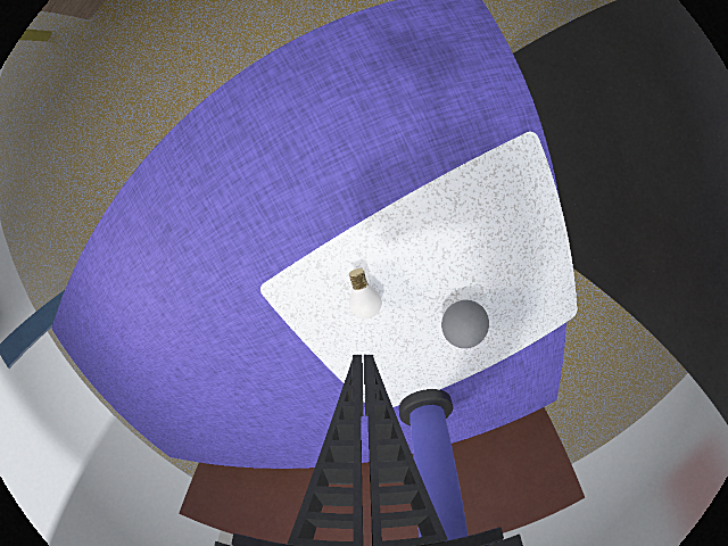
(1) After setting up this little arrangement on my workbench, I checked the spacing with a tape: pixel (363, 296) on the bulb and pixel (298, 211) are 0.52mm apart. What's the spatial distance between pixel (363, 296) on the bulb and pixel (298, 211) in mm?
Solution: I think there's been a mix-up: it looks like 112mm, not 0.52mm.
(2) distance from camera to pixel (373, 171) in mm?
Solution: 240mm
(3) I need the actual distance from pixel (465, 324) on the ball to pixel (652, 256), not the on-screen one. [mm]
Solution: 554mm
